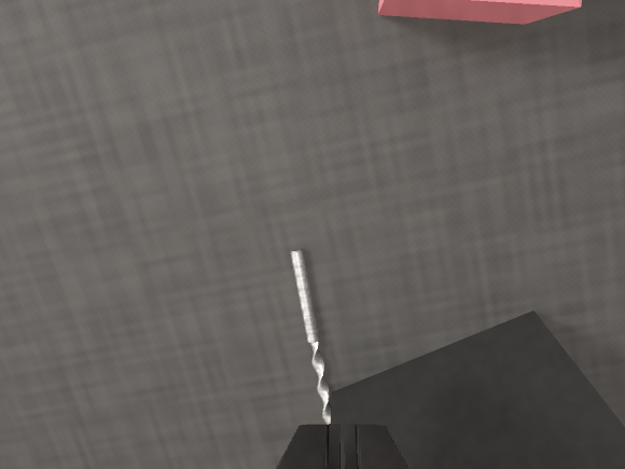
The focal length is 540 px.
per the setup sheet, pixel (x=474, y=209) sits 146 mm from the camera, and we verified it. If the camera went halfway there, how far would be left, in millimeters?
73
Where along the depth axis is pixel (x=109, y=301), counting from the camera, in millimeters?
162
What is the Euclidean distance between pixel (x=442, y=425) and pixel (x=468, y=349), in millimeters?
30
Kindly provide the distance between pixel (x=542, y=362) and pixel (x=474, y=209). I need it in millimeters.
43
